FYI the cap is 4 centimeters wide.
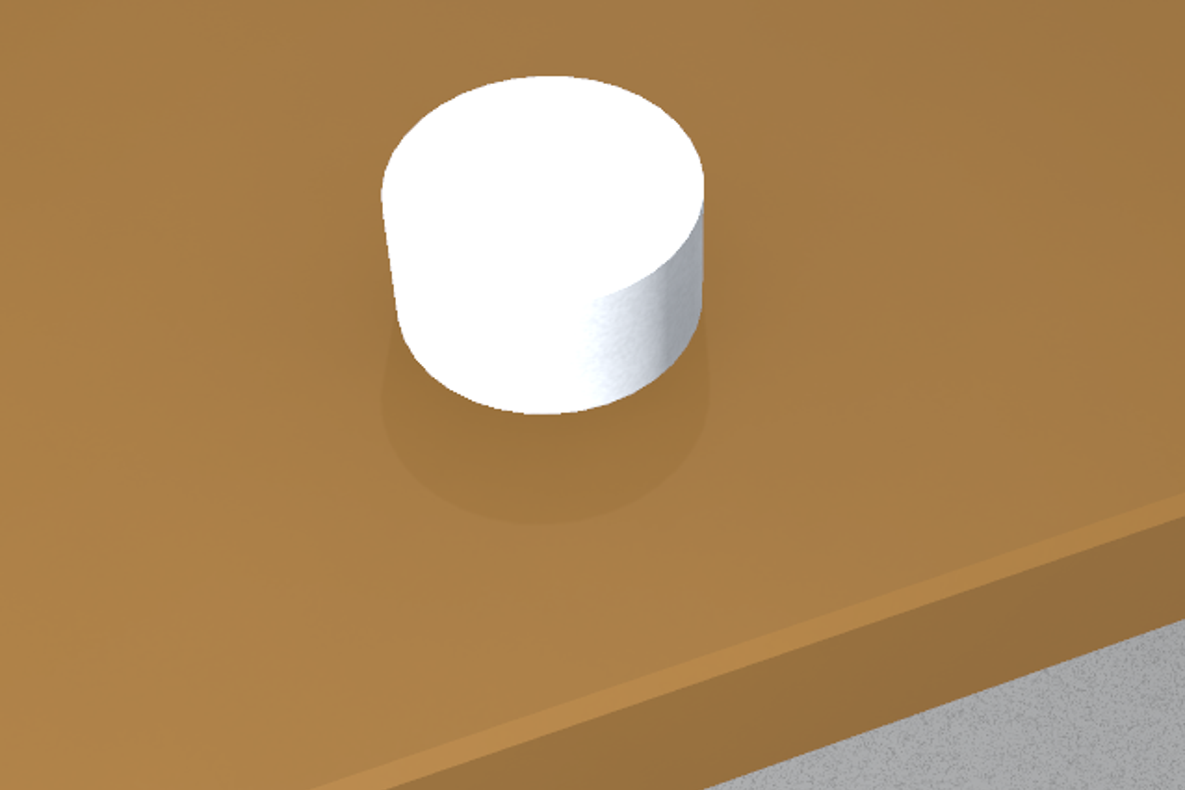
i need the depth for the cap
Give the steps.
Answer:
True span = 4.0 cm, as given
Edges: (389, 245), (703, 245)
Span in the image = 703 - 389 = 314 px
Focal length ≈ 2130 px
Depth = focal length × true span / span in the image = 2130 × 4.0 / 314 = 27.1 cm
